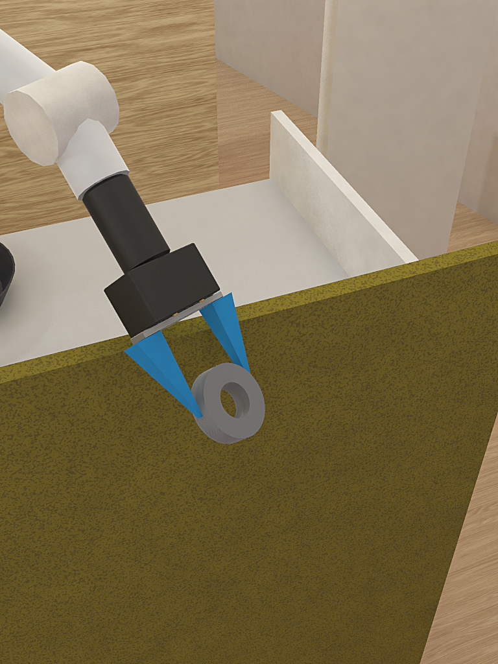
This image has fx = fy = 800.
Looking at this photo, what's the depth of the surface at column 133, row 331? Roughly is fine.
0.66 meters.
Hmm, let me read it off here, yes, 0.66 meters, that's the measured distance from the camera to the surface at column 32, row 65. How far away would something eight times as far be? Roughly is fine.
5.28 meters.
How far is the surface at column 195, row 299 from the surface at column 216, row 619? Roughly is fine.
0.57 meters.
